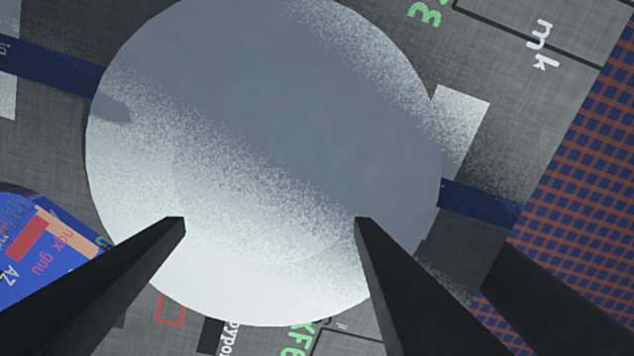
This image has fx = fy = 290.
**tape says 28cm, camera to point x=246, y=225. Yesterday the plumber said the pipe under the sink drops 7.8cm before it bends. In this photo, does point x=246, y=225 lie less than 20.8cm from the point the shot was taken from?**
No.

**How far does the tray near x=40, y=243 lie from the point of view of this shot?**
27.6cm.

